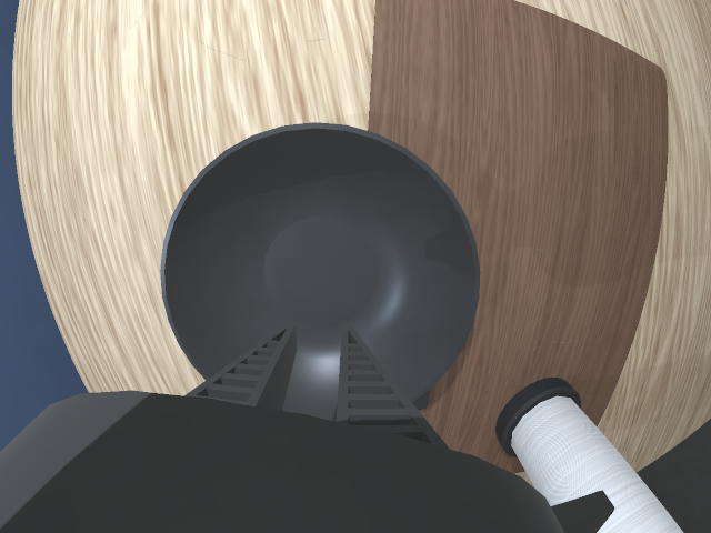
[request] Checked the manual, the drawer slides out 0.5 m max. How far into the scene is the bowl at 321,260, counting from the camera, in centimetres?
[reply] 22.4 cm.
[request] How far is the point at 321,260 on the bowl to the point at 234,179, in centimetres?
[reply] 7.9 cm.
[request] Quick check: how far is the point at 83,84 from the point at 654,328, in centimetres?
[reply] 60.3 cm.
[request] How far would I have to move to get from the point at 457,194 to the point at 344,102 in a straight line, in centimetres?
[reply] 9.8 cm.
